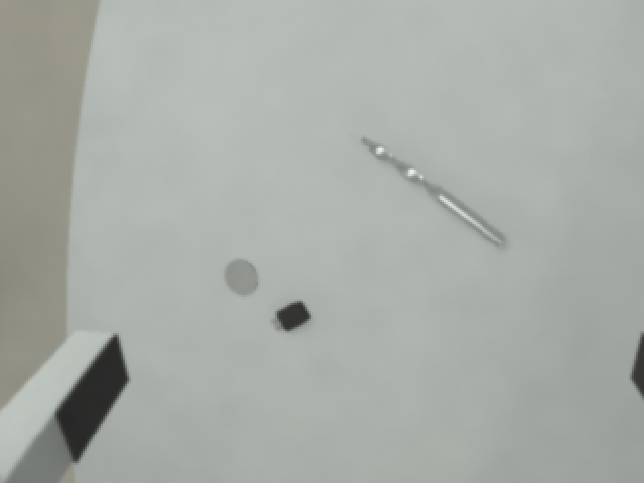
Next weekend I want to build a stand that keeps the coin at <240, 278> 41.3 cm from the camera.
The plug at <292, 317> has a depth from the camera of 34.7 cm.
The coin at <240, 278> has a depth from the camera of 36.1 cm.
